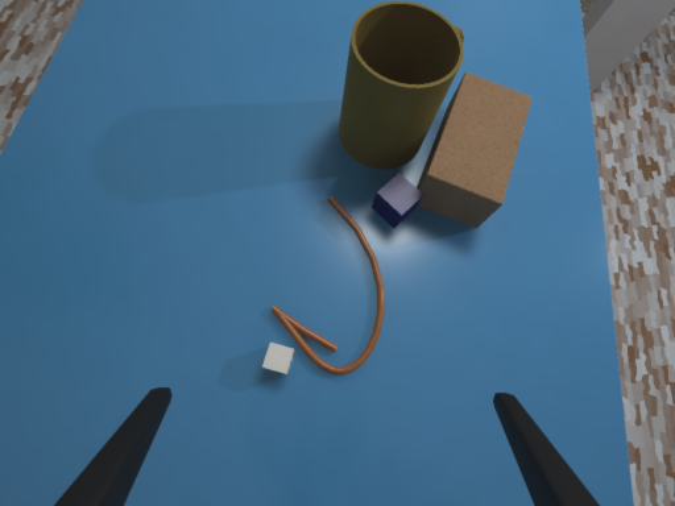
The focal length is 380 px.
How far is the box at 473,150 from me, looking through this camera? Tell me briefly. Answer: That's 32.9 centimetres.
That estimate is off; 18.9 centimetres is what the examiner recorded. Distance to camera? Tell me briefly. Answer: The depth is 18.9 centimetres.
